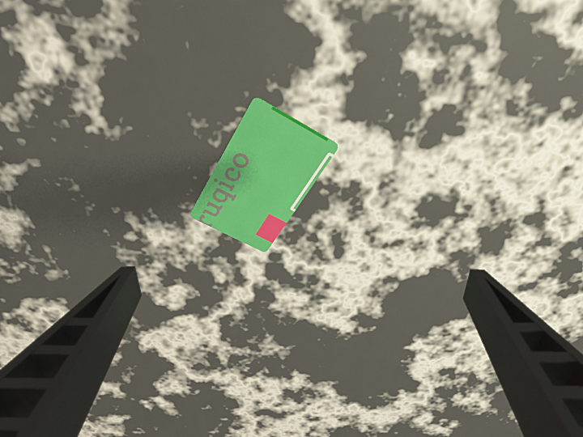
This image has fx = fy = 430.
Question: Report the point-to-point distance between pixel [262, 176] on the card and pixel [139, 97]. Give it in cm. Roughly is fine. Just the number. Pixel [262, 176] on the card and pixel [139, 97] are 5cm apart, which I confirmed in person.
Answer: 5

